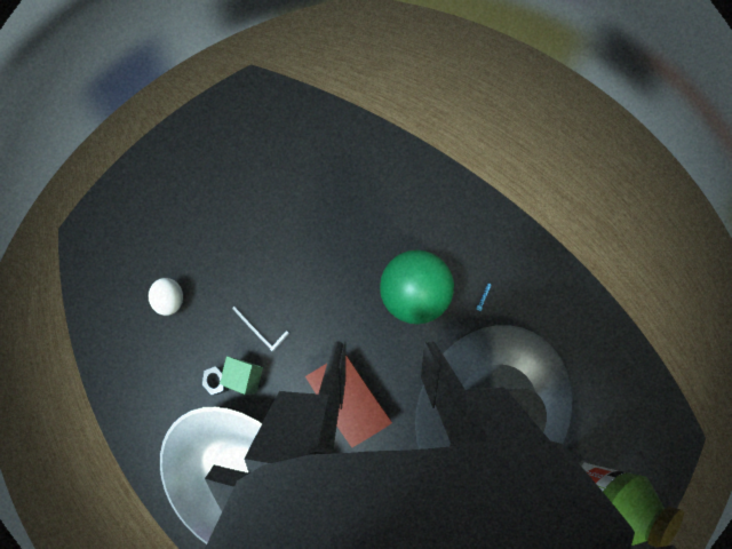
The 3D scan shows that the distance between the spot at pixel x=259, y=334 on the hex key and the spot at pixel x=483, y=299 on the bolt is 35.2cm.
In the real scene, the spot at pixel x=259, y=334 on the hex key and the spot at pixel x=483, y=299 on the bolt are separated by 35.2cm, point to point.
